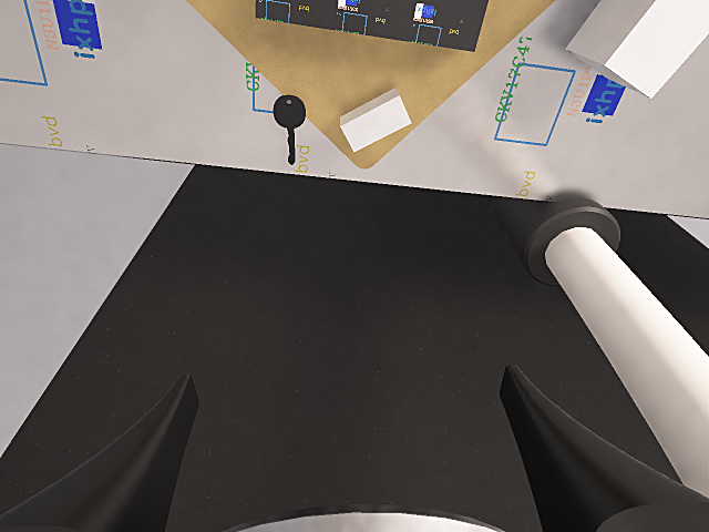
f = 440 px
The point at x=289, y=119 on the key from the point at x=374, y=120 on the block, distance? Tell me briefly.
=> 71 mm
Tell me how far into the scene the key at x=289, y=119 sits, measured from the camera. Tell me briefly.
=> Approximately 355 mm.
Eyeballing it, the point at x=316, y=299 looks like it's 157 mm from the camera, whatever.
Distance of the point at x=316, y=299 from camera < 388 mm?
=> nope
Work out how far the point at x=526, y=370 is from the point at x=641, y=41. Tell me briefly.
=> Around 451 mm, point to point.
